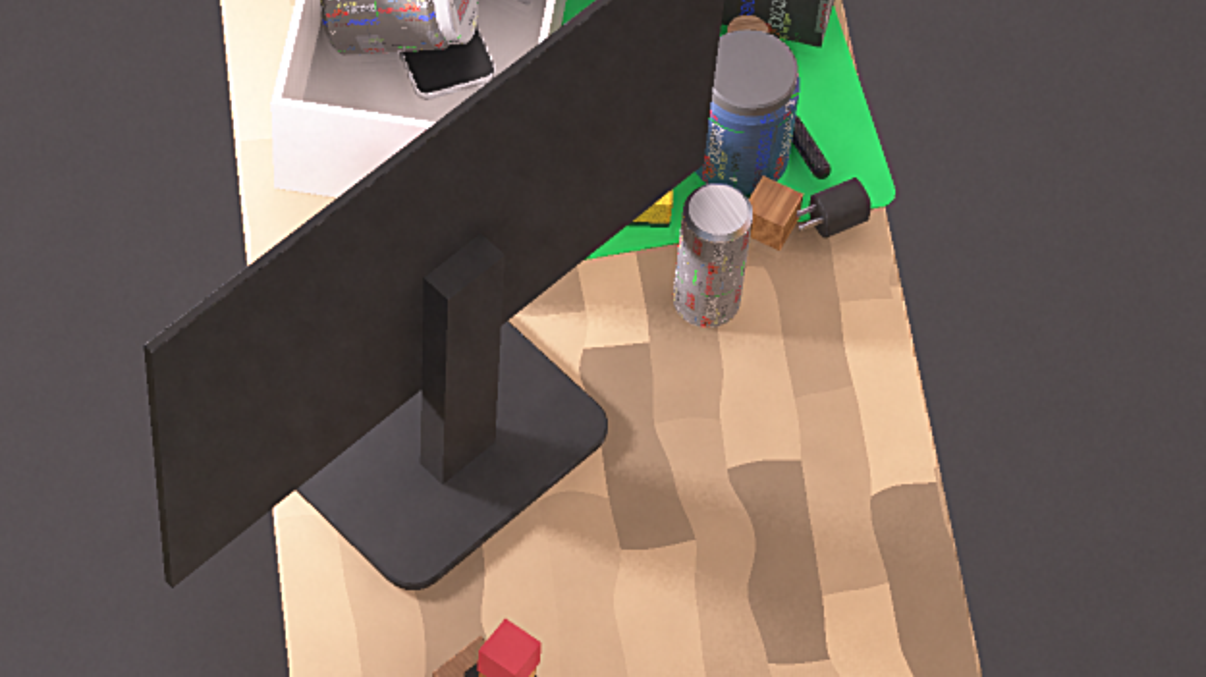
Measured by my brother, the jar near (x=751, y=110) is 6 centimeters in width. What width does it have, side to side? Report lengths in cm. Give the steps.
Real size = 6.0 cm (as stated)
So the width is 6.0 cm.
